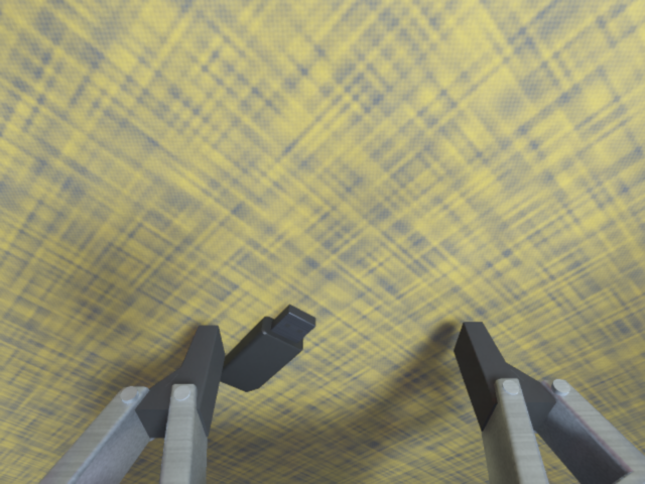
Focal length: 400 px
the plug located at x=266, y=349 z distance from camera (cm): 14.9
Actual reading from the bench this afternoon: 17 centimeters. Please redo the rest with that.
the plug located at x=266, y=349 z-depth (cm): 17
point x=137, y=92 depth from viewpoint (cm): 11.7
